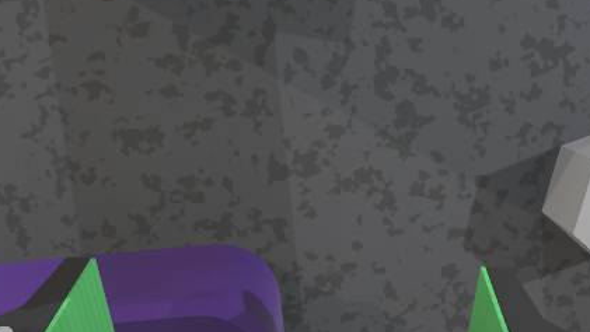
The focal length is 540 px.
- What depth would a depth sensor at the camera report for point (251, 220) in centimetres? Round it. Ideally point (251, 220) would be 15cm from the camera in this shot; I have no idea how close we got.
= 17
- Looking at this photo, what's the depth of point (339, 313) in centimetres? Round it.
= 18
